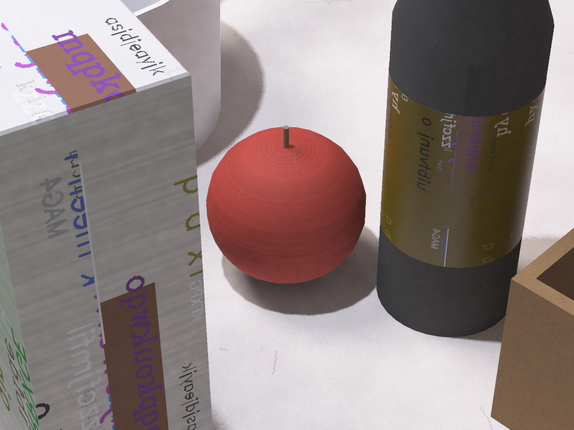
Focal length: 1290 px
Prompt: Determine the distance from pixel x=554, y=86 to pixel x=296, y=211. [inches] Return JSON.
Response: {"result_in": 8.7}

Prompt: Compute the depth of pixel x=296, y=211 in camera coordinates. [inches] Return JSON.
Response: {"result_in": 20.8}

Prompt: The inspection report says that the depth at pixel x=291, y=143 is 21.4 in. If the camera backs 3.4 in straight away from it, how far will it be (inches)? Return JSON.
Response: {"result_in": 24.8}

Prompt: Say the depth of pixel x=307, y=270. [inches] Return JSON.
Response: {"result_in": 21.4}

